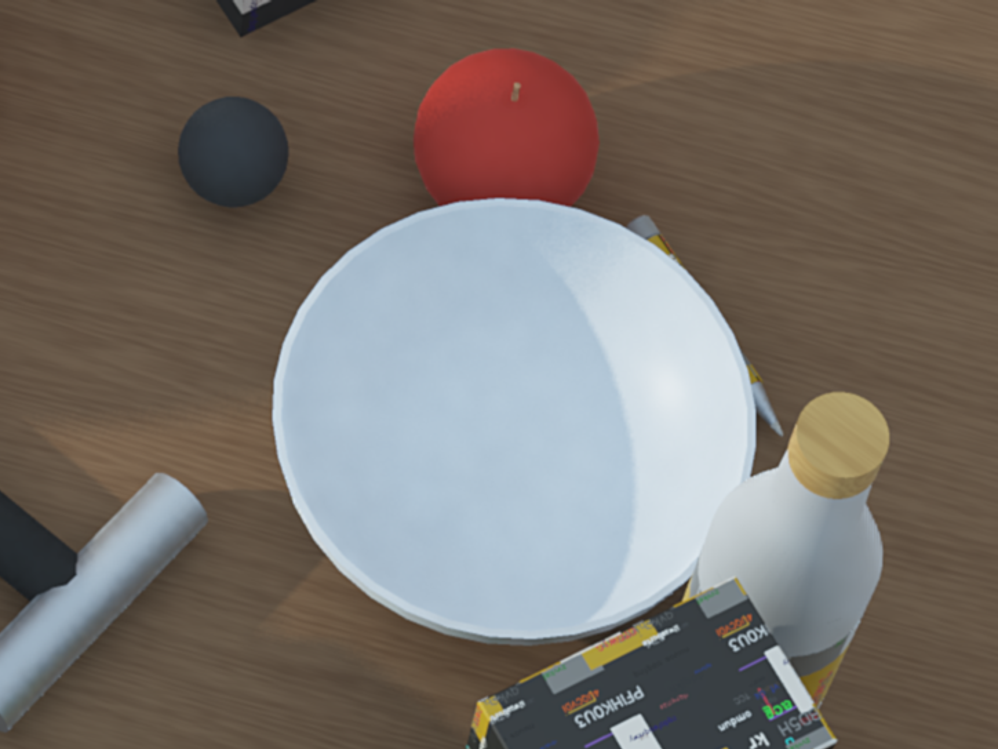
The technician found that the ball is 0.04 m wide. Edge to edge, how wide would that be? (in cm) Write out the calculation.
True size ≈ 4.0 cm (from the question)
So the width is 4.0 cm.
